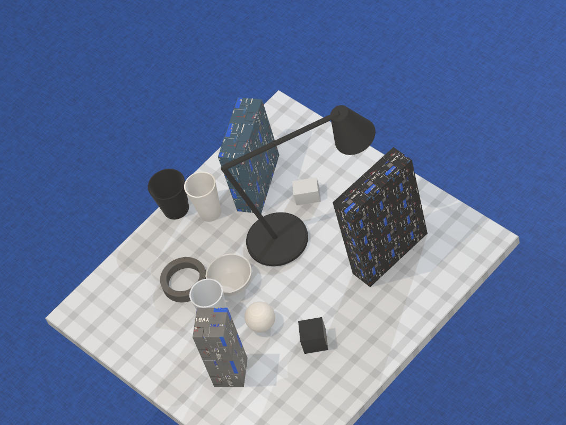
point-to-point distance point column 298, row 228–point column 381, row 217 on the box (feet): 1
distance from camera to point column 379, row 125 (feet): 16
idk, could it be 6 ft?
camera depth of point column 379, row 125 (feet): 16
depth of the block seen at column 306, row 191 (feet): 13
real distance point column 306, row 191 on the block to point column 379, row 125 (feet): 3
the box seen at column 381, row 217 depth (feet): 12
